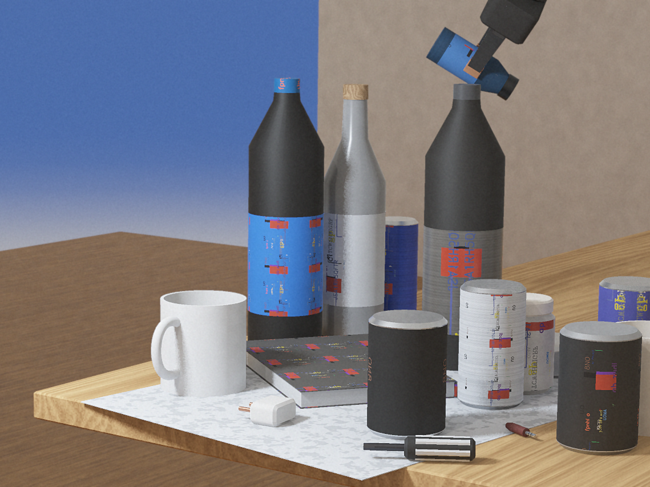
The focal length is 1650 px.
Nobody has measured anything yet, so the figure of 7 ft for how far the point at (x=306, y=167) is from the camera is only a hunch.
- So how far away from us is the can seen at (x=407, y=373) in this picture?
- 5 ft.
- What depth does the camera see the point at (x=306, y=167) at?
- 6 ft.
